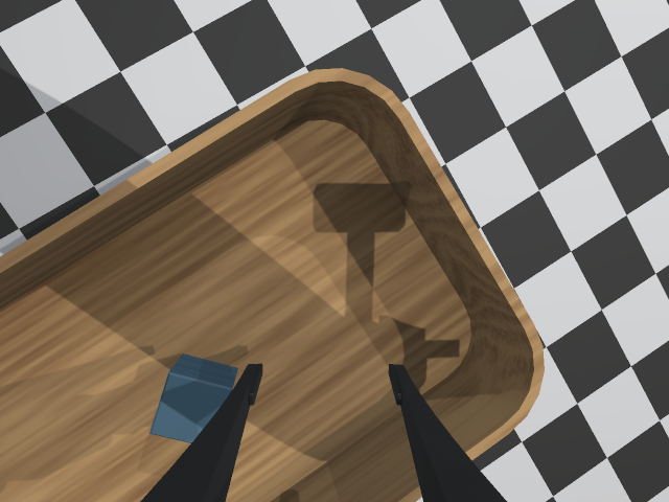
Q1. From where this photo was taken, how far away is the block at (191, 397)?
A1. approximately 216 millimeters

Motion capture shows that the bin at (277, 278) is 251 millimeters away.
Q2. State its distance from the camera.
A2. 251 millimeters

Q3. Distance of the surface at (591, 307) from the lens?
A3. approximately 283 millimeters

